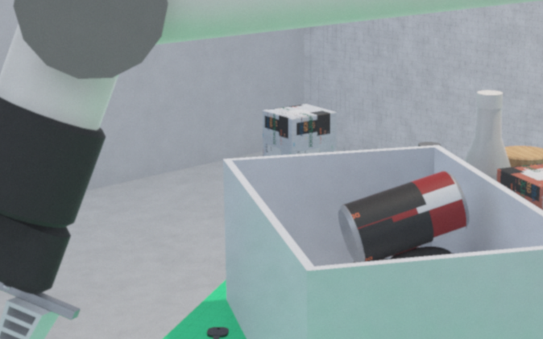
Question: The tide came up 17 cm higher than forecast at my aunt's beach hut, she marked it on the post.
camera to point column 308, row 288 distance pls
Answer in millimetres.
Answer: 895 mm

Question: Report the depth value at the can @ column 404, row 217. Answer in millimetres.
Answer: 1098 mm

